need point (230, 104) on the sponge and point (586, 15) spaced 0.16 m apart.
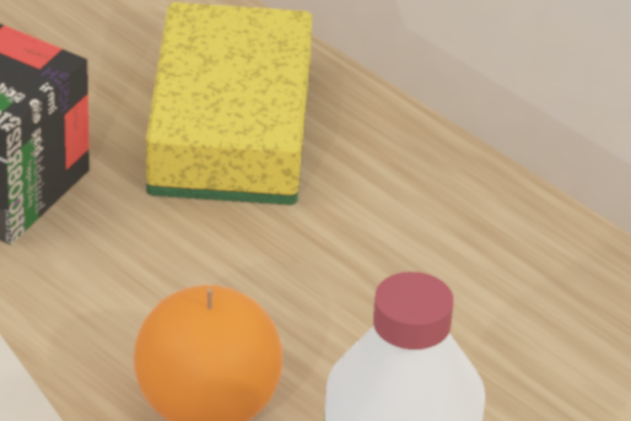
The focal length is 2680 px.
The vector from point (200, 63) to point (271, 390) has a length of 0.225 m.
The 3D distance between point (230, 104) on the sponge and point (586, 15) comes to 0.221 m.
